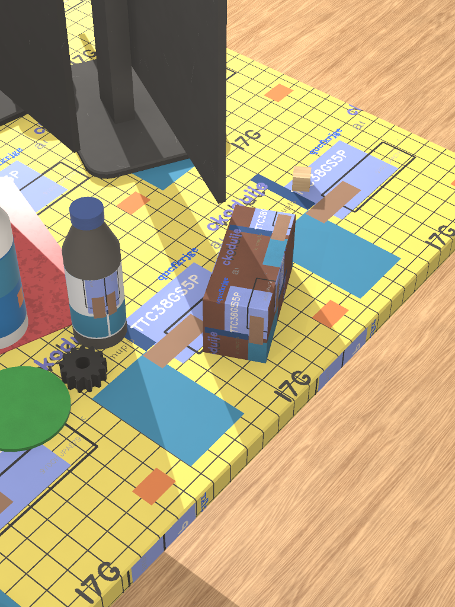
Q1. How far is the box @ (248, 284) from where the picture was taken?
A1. 102.5 centimetres

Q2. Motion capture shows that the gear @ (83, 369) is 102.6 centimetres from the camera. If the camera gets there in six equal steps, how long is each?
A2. 17.1 centimetres

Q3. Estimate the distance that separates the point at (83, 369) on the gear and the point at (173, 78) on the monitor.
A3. 31 centimetres

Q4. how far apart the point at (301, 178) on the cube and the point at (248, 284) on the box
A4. 23.4 centimetres

